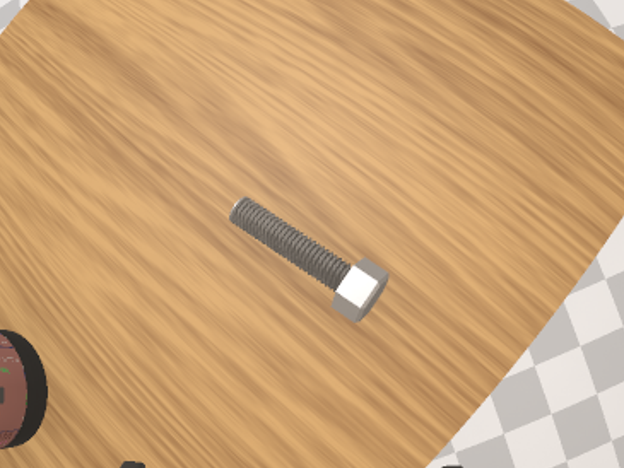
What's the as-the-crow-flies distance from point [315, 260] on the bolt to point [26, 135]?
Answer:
16.9 cm
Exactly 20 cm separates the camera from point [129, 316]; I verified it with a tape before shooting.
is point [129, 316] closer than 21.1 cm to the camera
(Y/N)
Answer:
Y
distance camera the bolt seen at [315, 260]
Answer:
17.9 cm
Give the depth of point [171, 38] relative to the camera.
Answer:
22.4 cm
